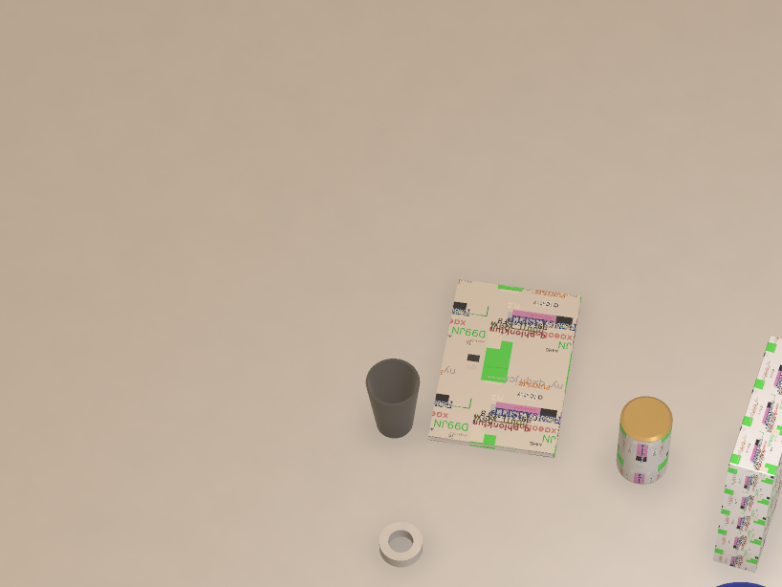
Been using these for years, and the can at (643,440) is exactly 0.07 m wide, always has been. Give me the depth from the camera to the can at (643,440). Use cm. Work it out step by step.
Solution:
Real size = 7.0 cm (from the question)
Opposite edges: (618, 437), (669, 443)
Size in the image = √((669 − 618)² + (443 − 437)²) = 51 px
Focal length ≈ 2880 px
Distance = focal length × real size ÷ size in the image = 2880 × 7.0 ÷ 51 = 395.3 cm
